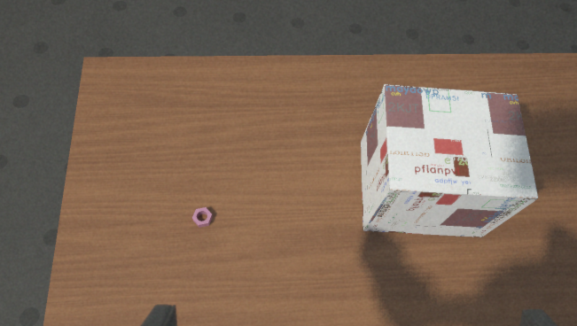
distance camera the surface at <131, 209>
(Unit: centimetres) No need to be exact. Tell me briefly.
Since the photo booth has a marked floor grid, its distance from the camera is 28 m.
That 28 m doesn't fit this picture. I'd estimate 28cm.

